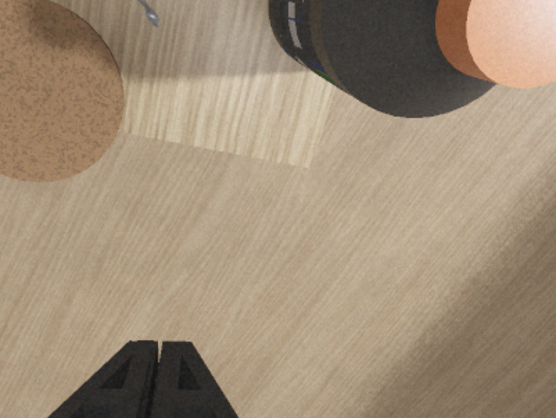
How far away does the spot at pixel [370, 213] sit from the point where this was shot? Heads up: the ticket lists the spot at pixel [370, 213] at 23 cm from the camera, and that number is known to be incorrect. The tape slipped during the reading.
28.9 cm
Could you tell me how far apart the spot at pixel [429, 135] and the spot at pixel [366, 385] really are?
18 cm
